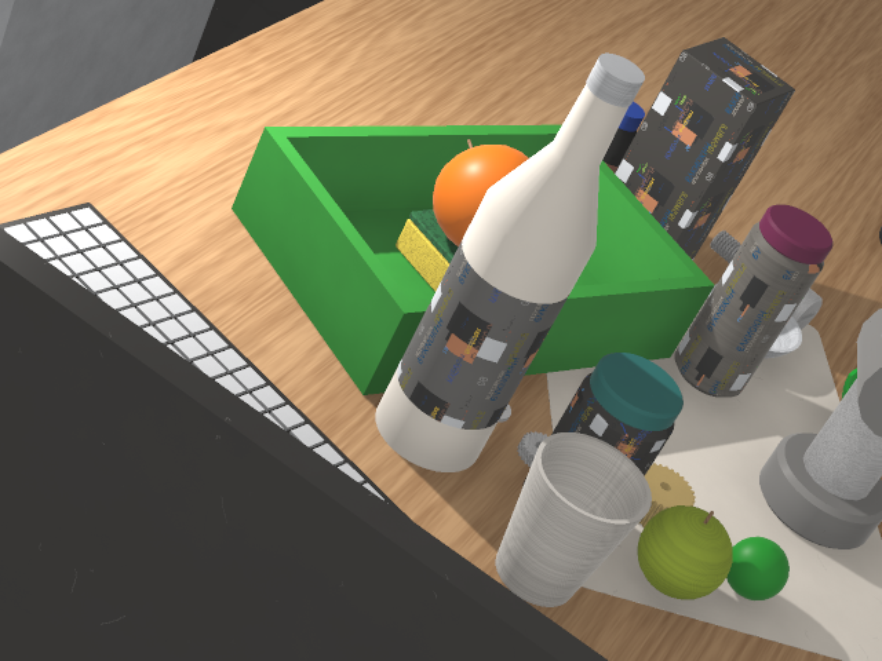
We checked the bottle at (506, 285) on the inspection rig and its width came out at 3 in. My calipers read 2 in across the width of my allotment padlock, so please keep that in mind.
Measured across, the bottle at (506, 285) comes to 3 in.
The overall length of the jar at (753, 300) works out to 6 in.
